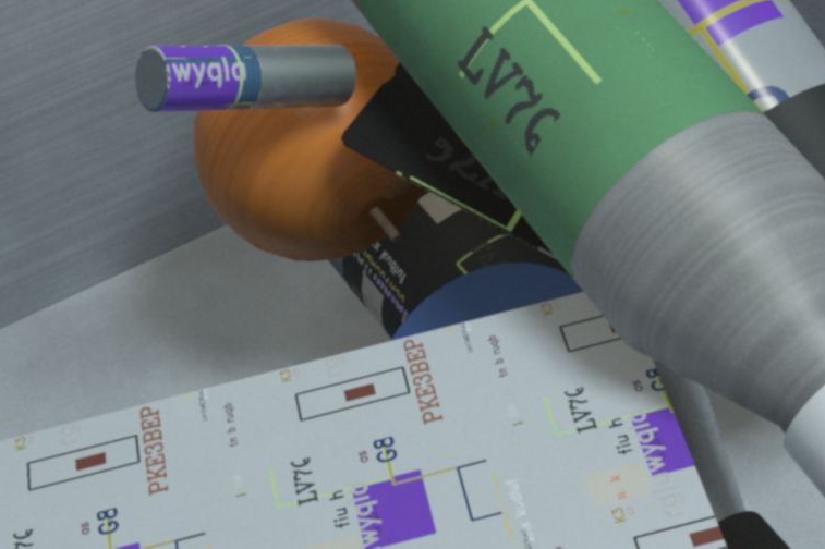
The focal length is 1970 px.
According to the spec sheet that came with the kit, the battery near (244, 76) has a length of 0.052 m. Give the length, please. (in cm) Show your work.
True size ≈ 5.2 cm (from the question)
No estimate is needed, so the answer is 5.2 cm.
